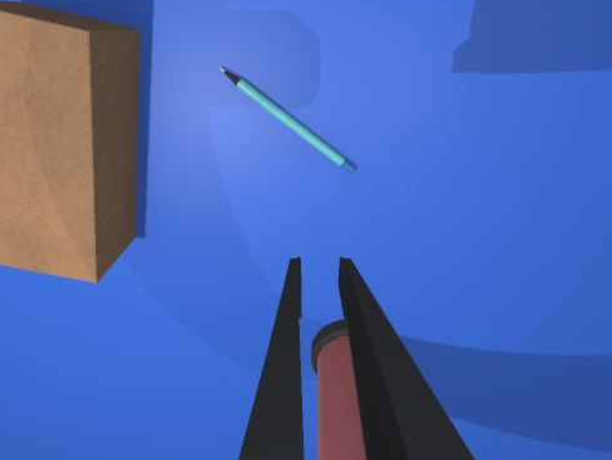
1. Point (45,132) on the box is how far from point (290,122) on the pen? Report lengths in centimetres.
17.9
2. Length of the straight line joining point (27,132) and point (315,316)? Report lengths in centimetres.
30.9
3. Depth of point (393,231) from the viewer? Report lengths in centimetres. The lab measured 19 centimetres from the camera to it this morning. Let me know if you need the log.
19
